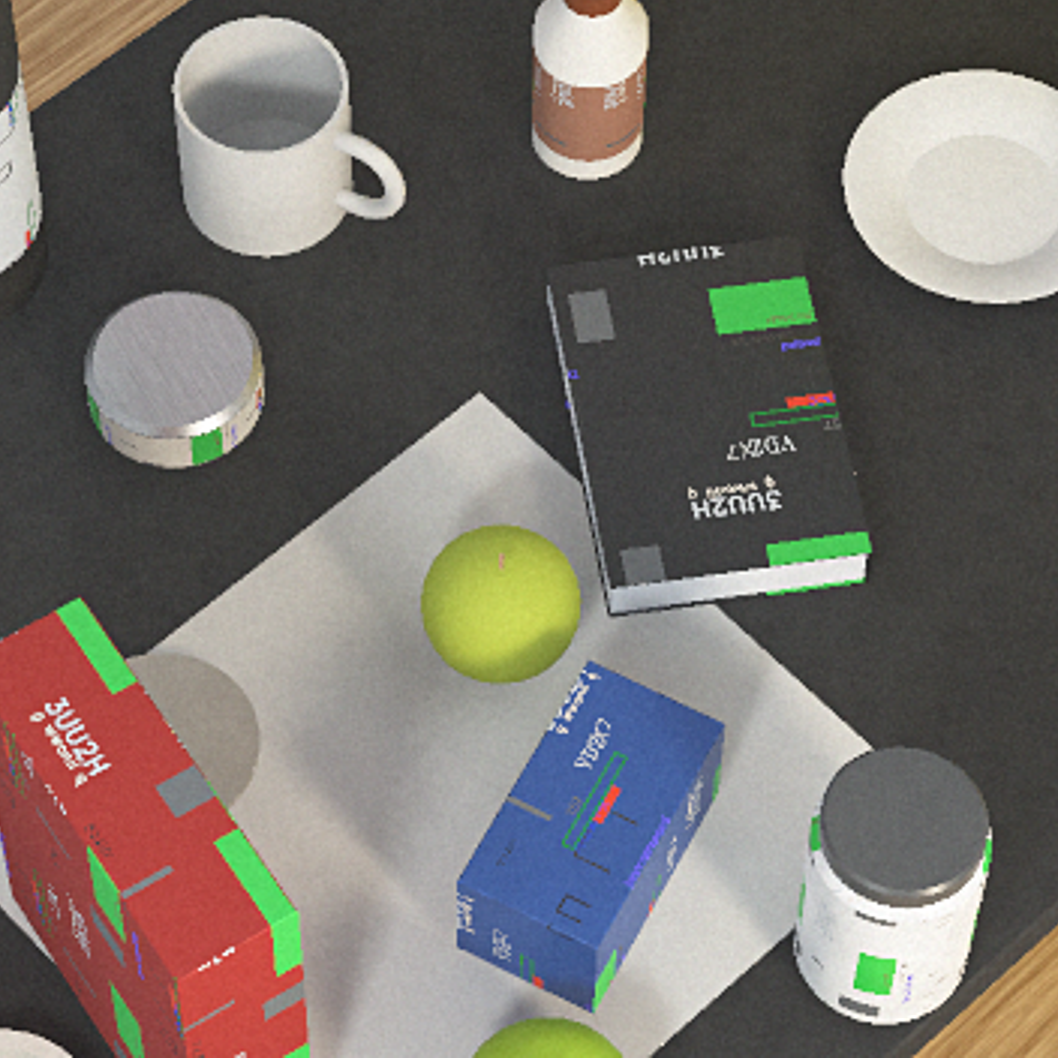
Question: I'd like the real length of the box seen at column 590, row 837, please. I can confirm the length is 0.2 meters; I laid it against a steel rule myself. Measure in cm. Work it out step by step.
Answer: Real span = 20.0 cm (from the question)
Answer: 20.0 cm
